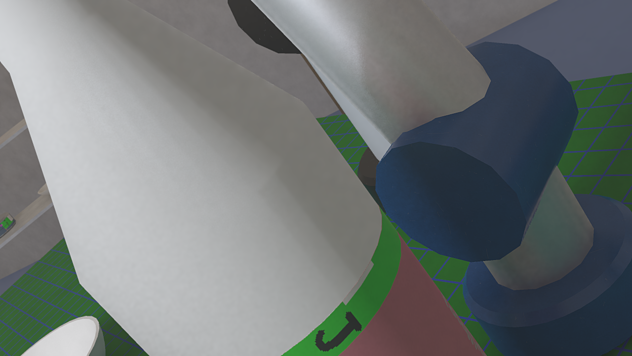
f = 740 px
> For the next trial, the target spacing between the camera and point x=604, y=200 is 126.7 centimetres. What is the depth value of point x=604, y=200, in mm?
Looks like 345 mm.
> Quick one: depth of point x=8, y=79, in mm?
3229 mm.
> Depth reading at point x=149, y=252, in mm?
Around 168 mm.
